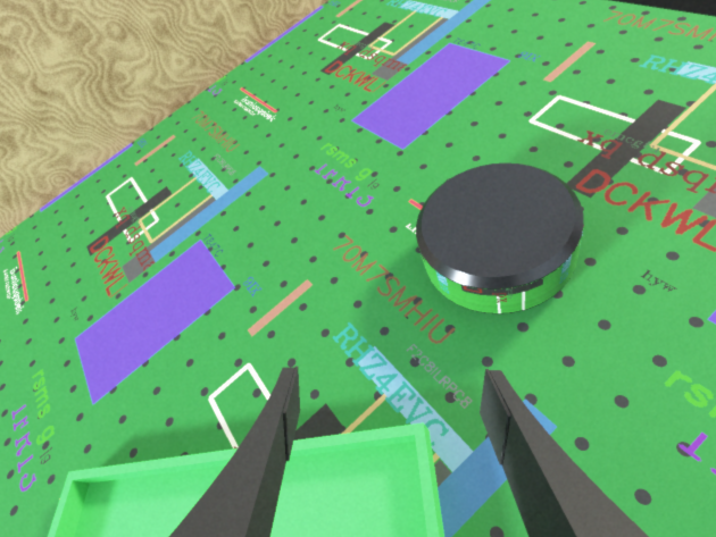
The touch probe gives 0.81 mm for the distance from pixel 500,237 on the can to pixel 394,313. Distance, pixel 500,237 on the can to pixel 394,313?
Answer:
It looks closer to 75 mm, so I'd double-check that 0.81 mm.
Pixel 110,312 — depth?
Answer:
Its depth is about 326 mm.
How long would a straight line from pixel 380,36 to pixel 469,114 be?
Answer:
The distance is about 175 mm.
